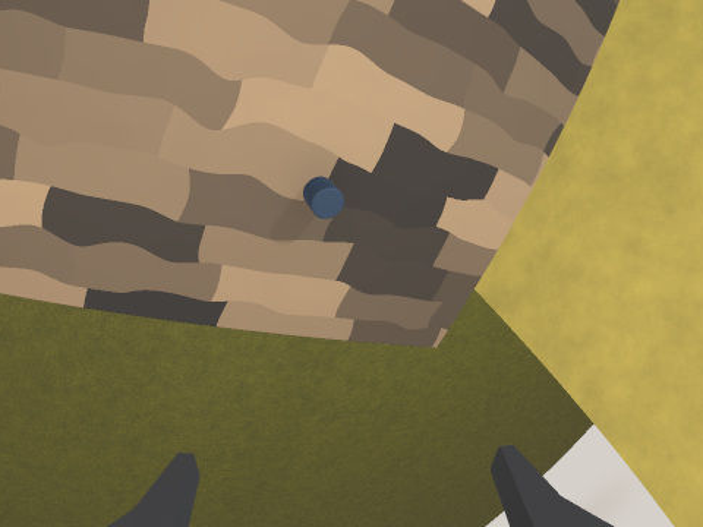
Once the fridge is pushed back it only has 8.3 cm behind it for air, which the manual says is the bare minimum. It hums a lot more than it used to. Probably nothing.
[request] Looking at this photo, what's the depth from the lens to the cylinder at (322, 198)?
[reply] The cylinder at (322, 198) sits about 34.6 cm away.
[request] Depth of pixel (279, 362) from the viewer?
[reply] That's 166.5 cm.
